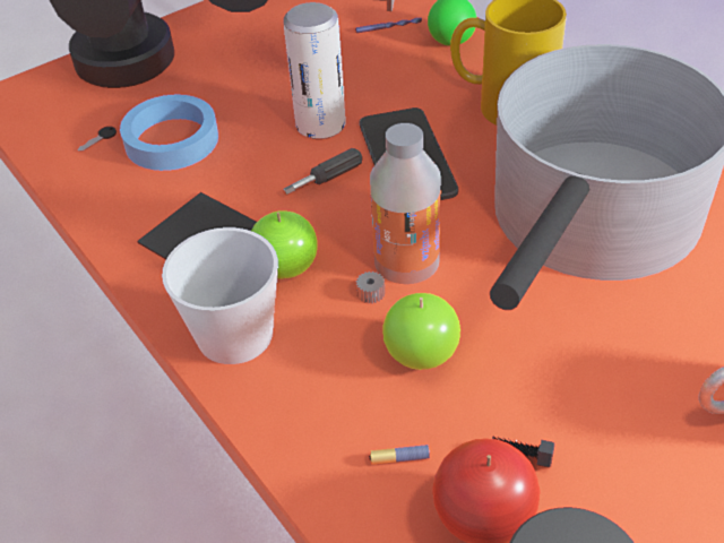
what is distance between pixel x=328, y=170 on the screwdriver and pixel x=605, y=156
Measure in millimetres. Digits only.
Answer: 277
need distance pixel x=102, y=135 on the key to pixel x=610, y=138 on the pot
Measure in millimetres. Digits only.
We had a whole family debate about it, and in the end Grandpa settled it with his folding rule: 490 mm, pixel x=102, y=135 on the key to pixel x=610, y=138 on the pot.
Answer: 490
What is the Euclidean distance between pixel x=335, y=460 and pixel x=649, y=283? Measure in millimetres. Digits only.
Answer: 298
